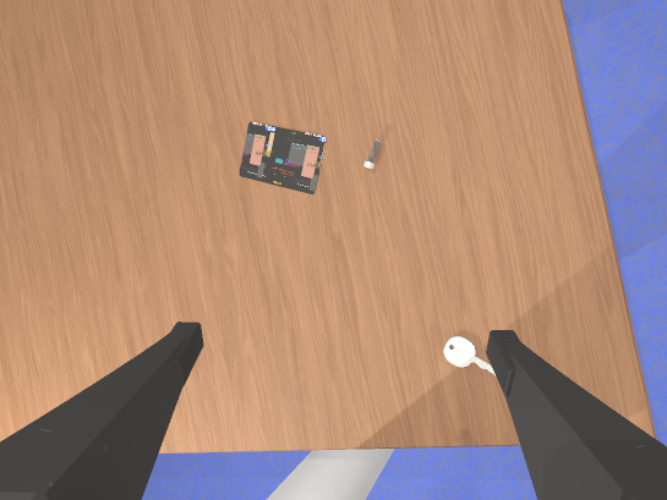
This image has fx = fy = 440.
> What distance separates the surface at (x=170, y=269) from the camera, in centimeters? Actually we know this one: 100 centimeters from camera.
100 centimetres.
